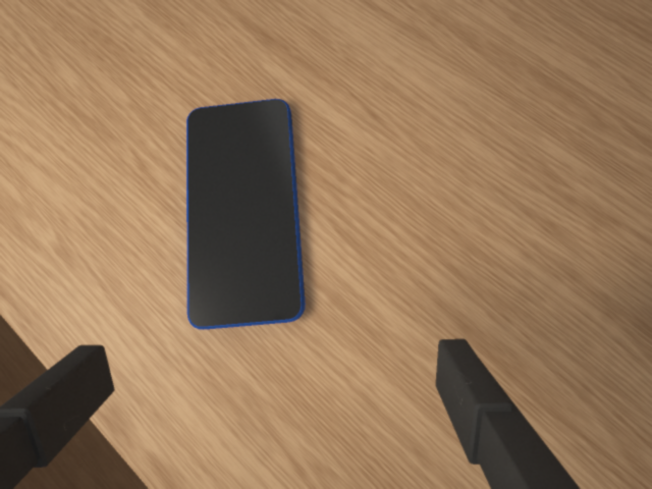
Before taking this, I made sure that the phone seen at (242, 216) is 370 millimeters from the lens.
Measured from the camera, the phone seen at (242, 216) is 370 millimeters away.
